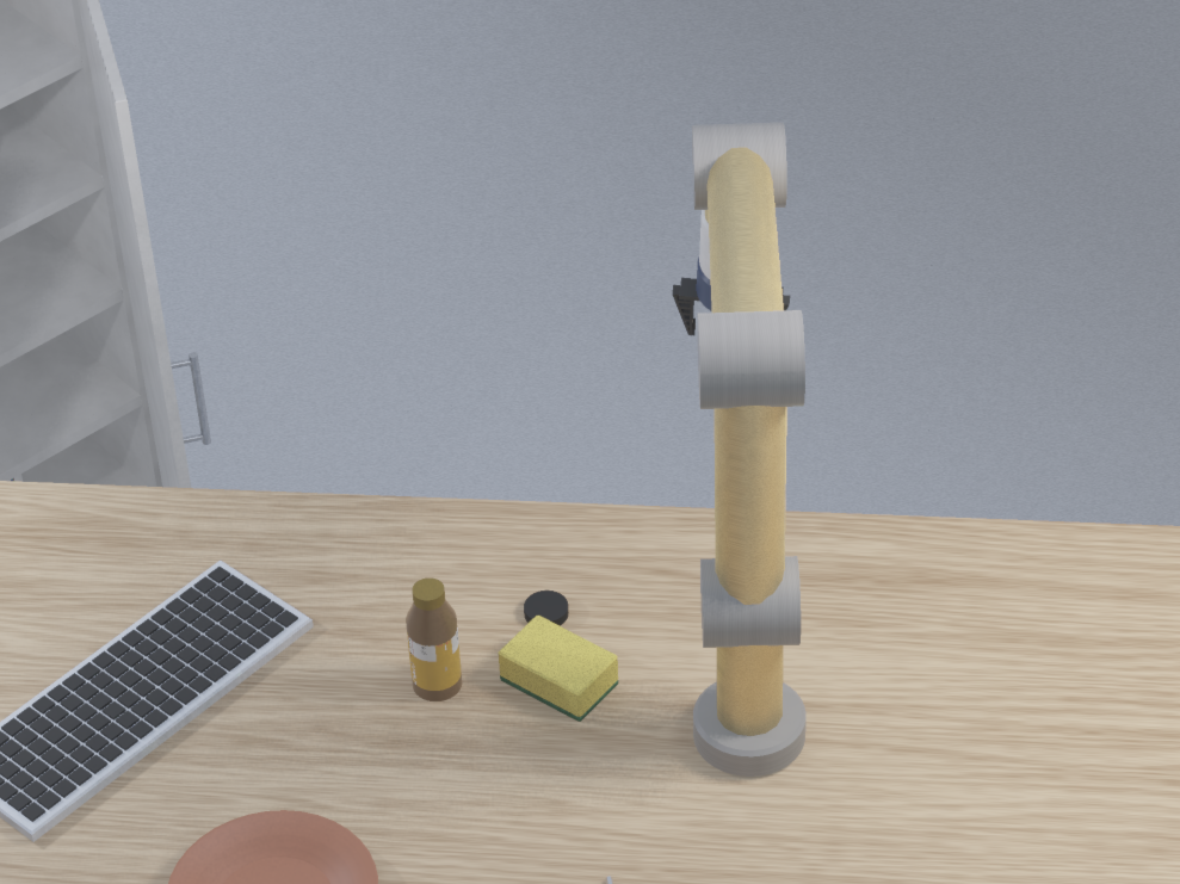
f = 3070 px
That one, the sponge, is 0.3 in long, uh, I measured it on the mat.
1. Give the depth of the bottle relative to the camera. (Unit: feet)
9.4 ft
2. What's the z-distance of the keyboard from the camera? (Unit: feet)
9.5 ft
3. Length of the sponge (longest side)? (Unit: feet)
That 0.3 in doesn't fit this picture. I'd estimate 0.3 ft.
